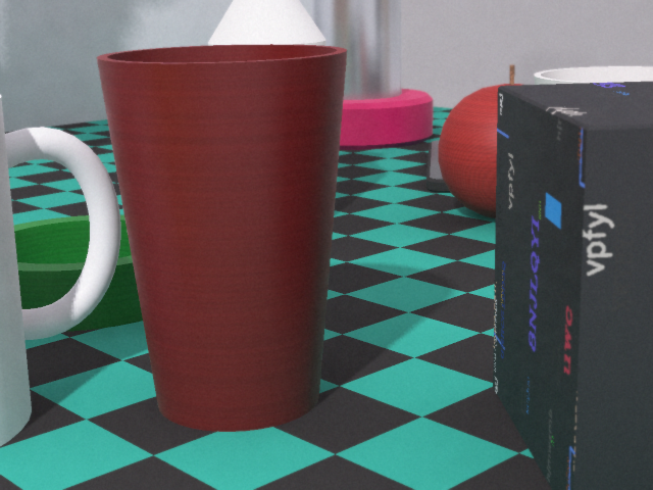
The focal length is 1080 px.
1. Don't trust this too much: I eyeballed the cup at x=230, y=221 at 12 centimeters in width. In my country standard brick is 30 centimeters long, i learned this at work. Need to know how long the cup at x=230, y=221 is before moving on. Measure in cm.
I'd say 12 centimeters.
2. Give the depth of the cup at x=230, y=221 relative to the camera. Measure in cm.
30 centimeters, roughly.
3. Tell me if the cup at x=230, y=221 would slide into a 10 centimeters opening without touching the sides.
yes
